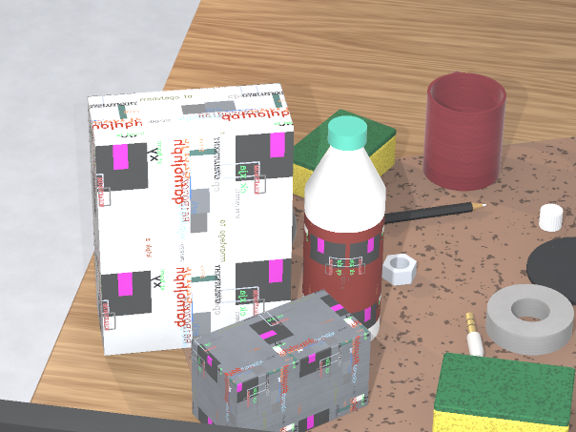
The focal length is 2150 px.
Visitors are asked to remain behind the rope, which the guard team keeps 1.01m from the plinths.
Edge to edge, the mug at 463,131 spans 0.07m.
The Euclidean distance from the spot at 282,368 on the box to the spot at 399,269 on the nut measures 0.24m.
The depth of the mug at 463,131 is 1.89m.
